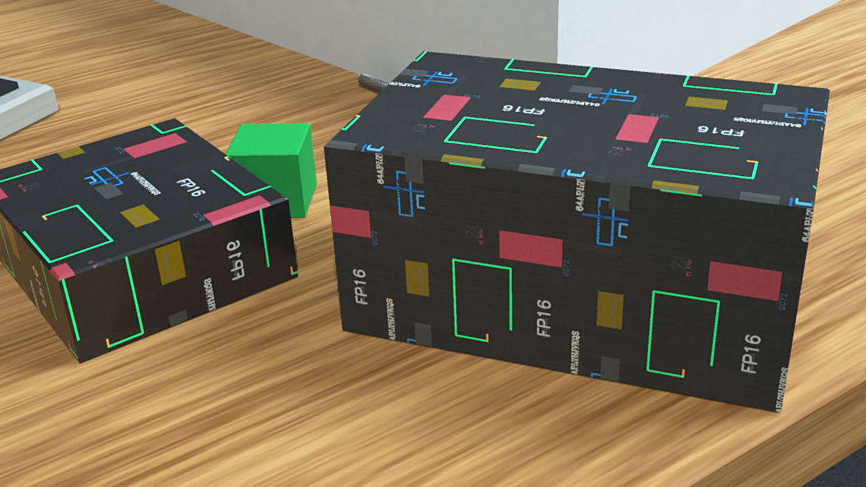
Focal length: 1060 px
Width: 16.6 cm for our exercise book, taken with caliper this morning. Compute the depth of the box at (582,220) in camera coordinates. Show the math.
Actual size: about 12.1 cm
Endpoints: (326, 174), (806, 250)
Size in pixels = sqrt((806 - 326)^2 + (250 - 174)^2) = 486 px
Depth = focal length * actual size / size in pixels = 1060 * 12.1 / 486 = 26.4 cm
